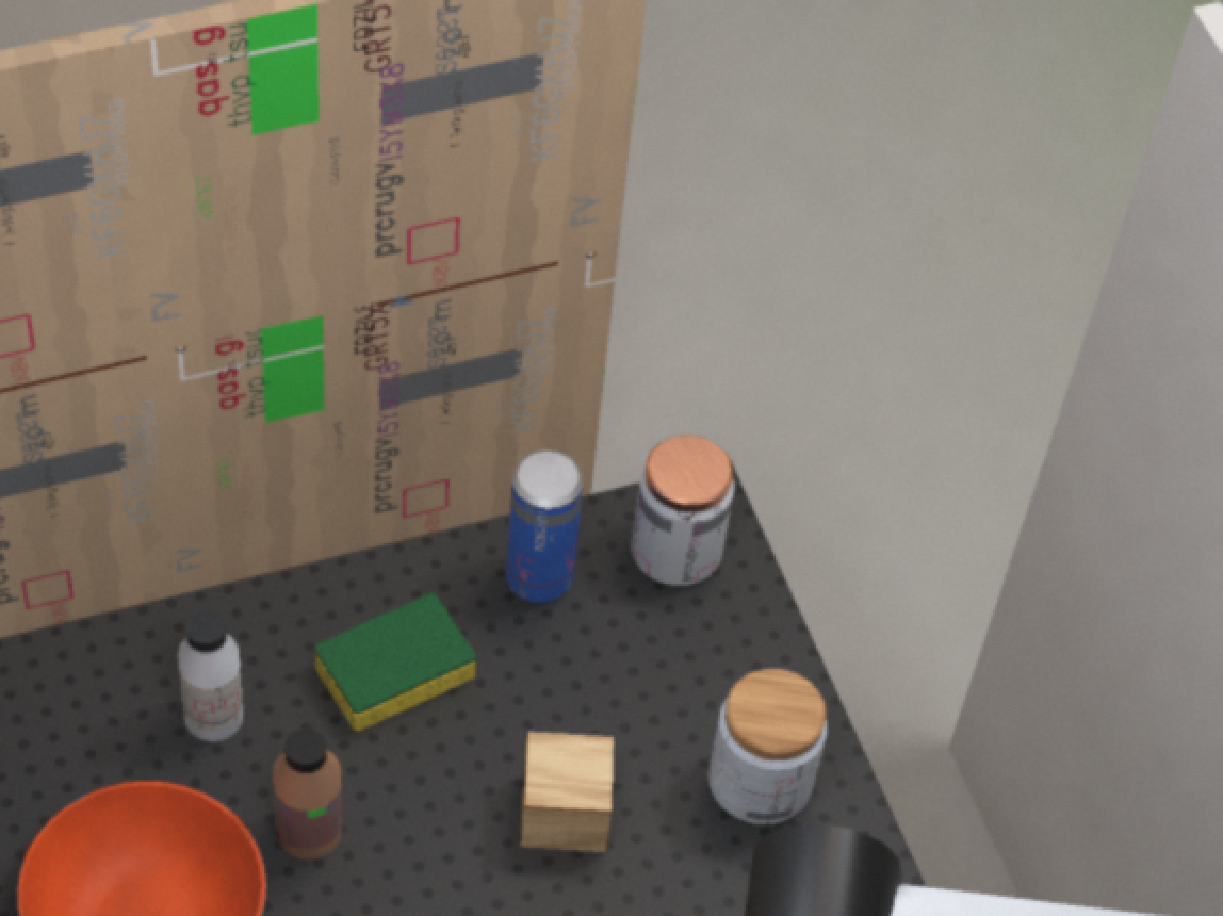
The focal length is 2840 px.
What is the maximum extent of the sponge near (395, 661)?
0.11 meters
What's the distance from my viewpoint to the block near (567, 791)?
2.06 meters
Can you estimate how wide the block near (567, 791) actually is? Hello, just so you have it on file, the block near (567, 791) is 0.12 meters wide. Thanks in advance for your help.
0.12 meters
